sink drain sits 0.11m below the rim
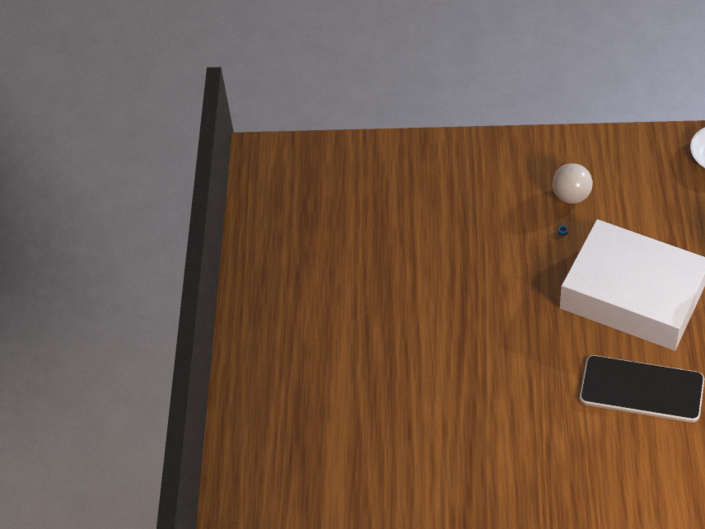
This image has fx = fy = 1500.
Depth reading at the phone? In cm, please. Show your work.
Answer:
Real span ≈ 15.5 cm
Edge pixels: (582, 379), (702, 398)
Span in pixels = √((702 - 582)² + (398 - 379)²) = 121 px
Depth = focal length · real span / span in pixels = 1500 · 15.5 / 121 = 192.1 cm
